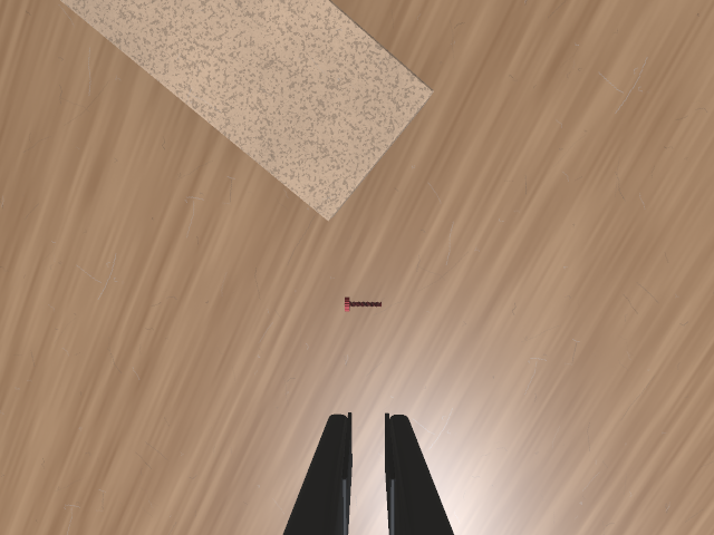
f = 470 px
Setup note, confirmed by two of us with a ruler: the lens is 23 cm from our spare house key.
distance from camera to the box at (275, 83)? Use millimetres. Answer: 190
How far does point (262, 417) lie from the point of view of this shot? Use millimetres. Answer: 253
